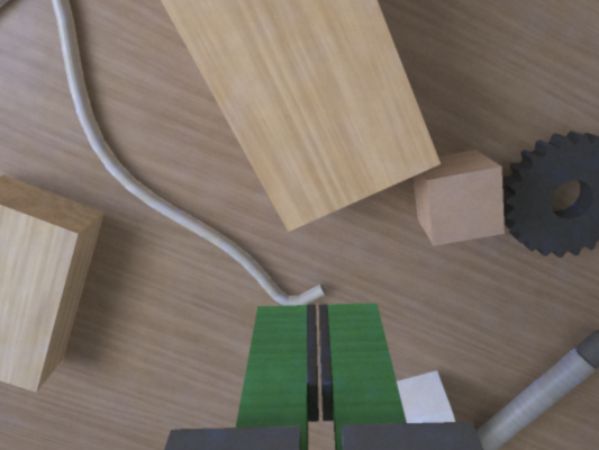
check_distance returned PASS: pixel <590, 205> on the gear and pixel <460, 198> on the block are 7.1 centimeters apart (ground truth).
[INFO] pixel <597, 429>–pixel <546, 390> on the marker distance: 6.1 centimeters
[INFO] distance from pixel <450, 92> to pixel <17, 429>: 31.6 centimeters
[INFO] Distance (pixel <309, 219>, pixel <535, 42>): 12.3 centimeters
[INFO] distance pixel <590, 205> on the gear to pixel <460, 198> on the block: 7.1 centimeters
